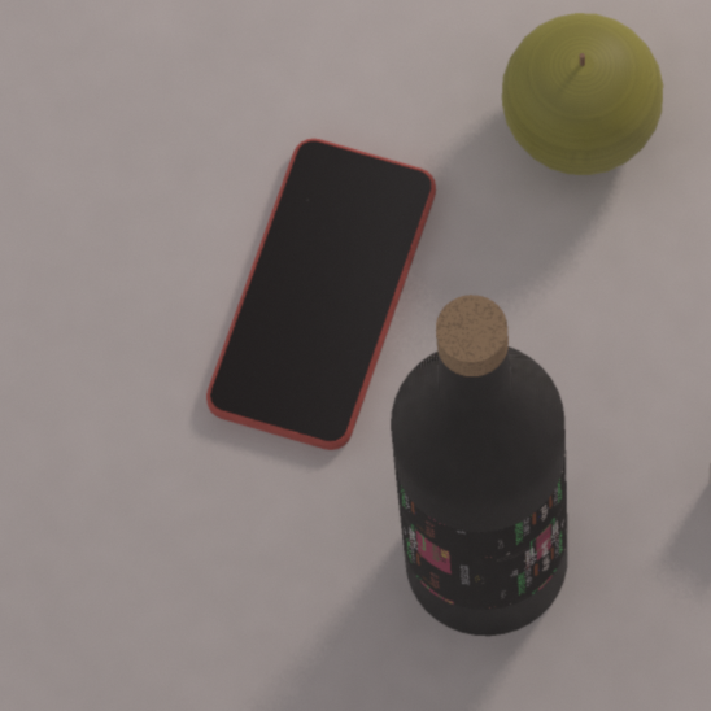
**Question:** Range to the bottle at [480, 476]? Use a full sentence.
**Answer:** The bottle at [480, 476] sits 2.34 m from the camera.

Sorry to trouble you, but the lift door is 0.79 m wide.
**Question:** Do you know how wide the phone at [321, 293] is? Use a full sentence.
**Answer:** Width-wise, the phone at [321, 293] comes in at 0.07 m.

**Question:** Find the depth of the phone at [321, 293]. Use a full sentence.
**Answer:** The scene depth at the phone at [321, 293] is 2.58 m.

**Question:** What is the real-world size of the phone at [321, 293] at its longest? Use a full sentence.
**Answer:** The longest visible dimension of the phone at [321, 293] is 0.15 m.

